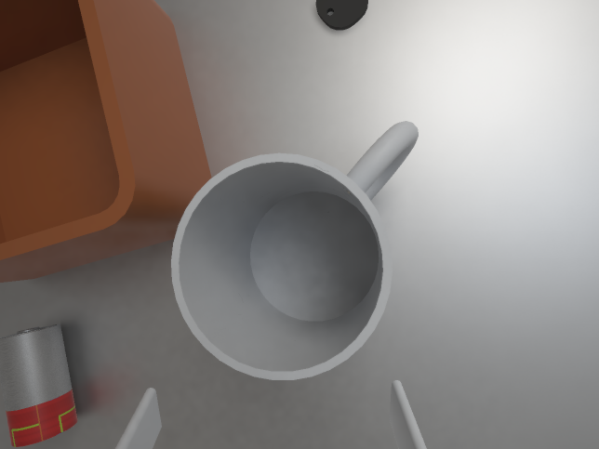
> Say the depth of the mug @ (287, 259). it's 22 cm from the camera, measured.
22 cm
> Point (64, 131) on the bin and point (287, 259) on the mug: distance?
about 16.9 cm
